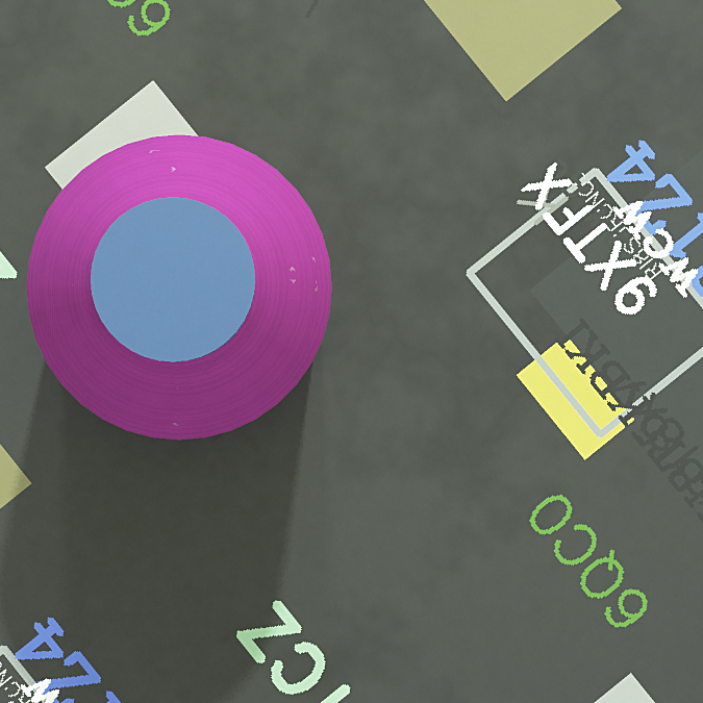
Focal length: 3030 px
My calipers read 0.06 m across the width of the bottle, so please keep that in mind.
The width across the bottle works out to 0.06 m.
